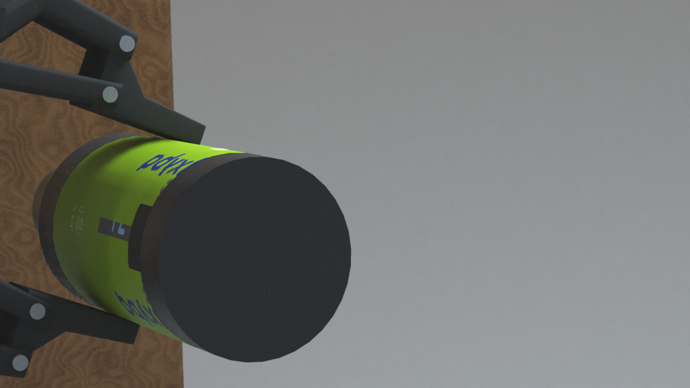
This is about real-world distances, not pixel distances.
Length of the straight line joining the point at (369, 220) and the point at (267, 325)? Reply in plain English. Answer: It's about 183.8 cm.
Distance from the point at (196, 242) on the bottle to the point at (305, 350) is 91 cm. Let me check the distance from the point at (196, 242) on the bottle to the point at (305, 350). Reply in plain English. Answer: Straight line: 91 cm.
